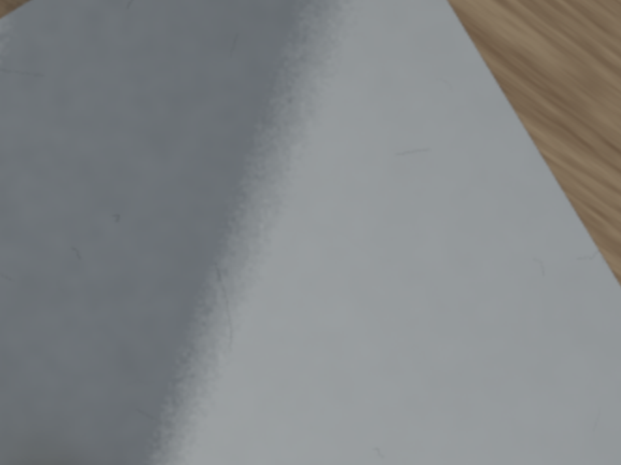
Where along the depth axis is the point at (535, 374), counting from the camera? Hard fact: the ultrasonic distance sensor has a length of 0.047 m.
0.326 m or so.
